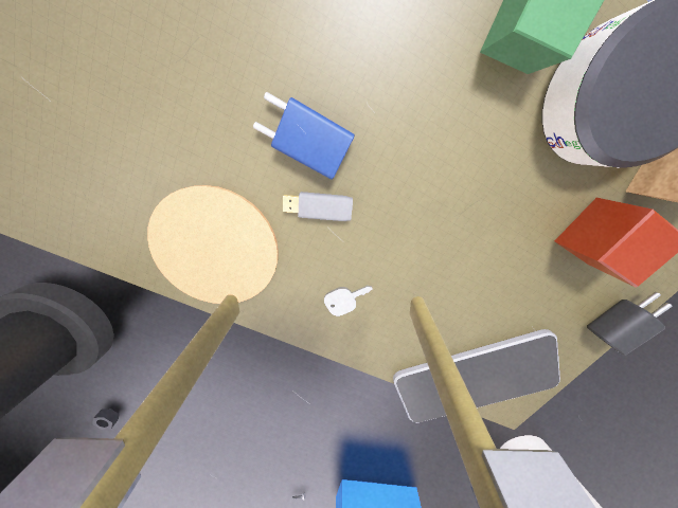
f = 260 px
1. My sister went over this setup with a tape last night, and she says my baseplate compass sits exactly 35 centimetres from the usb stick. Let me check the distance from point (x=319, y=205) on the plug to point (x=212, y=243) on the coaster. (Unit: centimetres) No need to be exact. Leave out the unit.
9
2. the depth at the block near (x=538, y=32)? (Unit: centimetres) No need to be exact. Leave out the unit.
13
